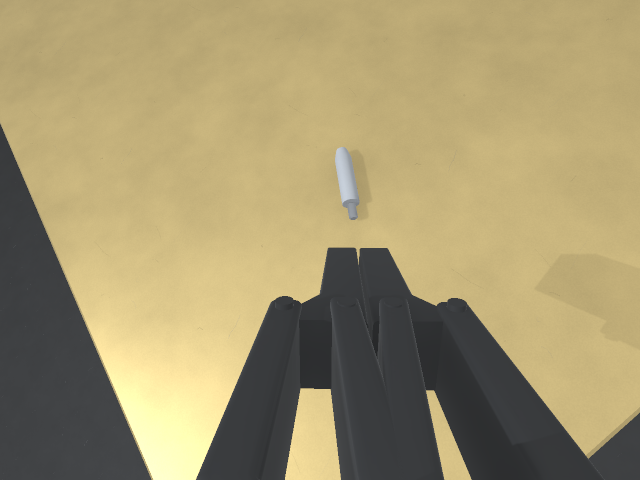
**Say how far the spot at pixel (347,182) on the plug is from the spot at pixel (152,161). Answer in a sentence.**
They're about 0.157 m apart.

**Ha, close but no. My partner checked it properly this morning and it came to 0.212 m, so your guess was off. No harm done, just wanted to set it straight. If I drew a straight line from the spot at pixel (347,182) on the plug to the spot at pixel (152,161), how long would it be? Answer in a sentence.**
It comes to 0.212 m.

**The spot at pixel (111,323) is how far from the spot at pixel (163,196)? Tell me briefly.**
Straight line: 0.127 m.

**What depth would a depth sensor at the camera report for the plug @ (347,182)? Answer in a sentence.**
The depth is 0.359 m.

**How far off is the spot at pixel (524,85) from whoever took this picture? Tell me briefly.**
0.382 m.

